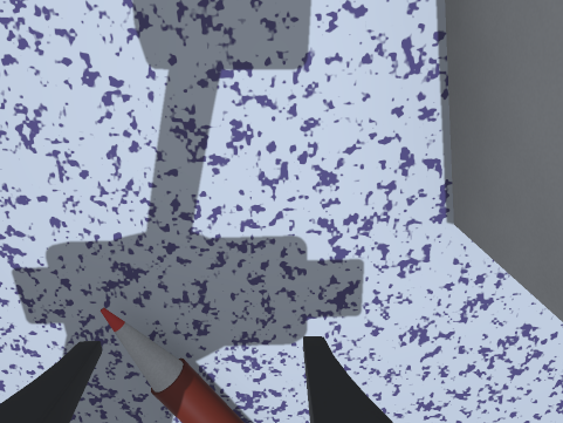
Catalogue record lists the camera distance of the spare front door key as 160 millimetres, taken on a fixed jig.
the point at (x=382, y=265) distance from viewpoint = 148 millimetres
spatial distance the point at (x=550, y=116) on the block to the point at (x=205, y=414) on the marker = 145 millimetres
